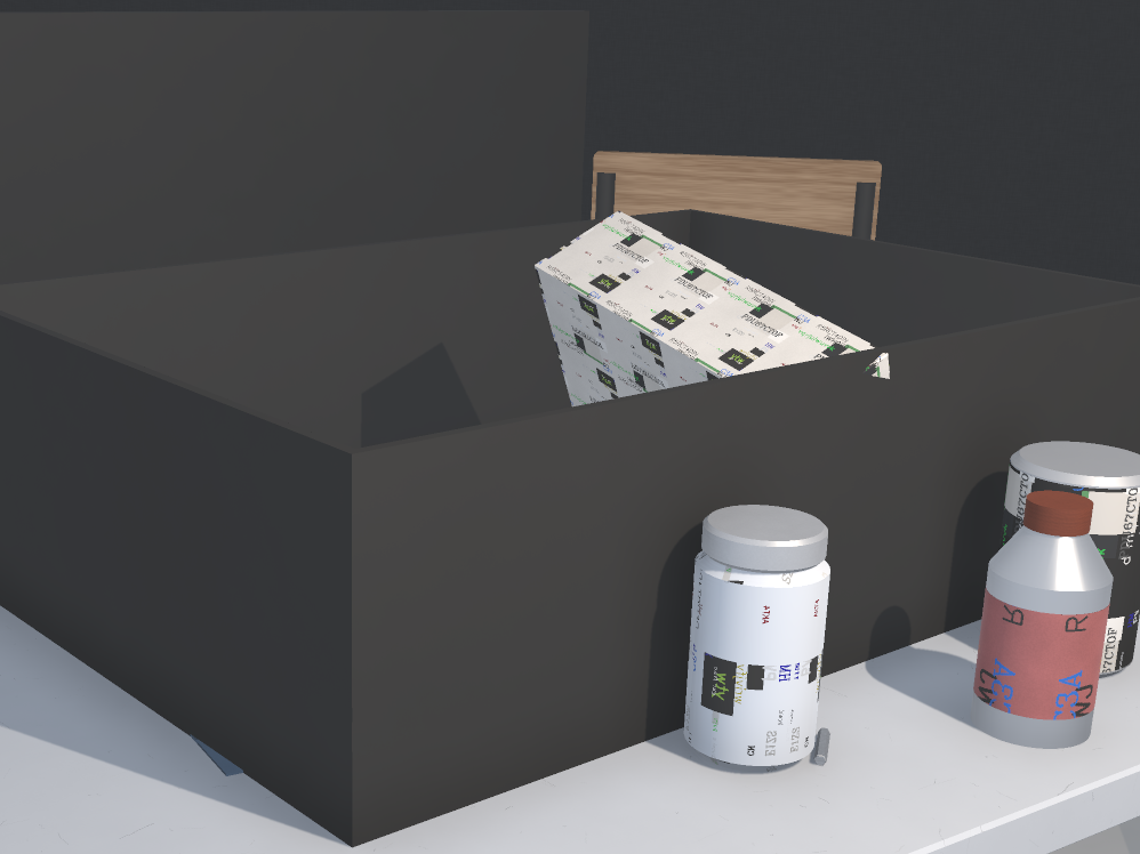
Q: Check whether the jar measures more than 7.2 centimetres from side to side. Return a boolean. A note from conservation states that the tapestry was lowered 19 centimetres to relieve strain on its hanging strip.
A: false
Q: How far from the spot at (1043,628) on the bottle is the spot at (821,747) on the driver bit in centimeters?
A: roughly 11.6 centimetres
